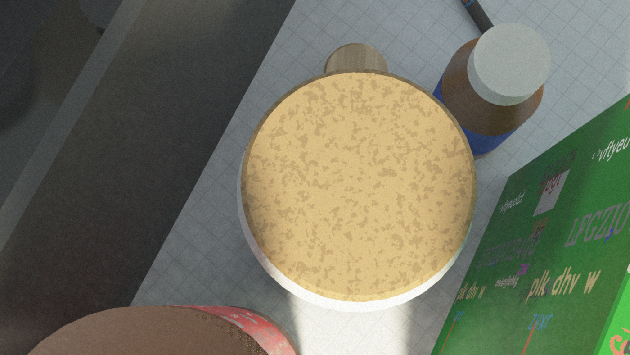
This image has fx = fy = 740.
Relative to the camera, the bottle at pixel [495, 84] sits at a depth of 284 millimetres.
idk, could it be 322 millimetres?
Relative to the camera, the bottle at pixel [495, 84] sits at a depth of 284 millimetres.
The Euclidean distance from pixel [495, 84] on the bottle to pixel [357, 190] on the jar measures 85 millimetres.
